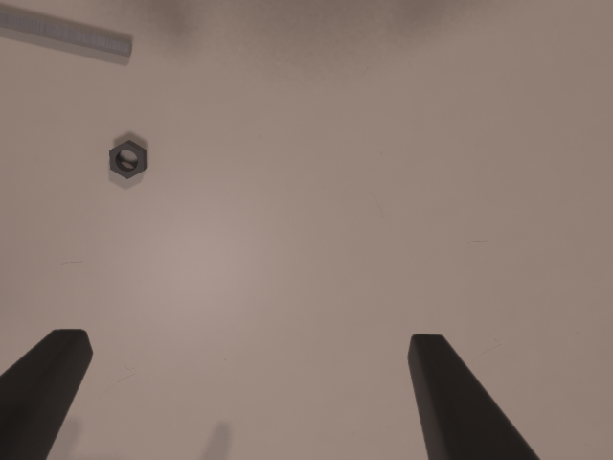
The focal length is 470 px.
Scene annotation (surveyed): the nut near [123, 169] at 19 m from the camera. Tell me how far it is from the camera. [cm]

I think there's been a mix-up: it looks like 19 centimeters, not 19 m.

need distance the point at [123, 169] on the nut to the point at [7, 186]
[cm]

approximately 5 centimeters

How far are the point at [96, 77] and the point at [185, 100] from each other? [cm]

approximately 3 centimeters

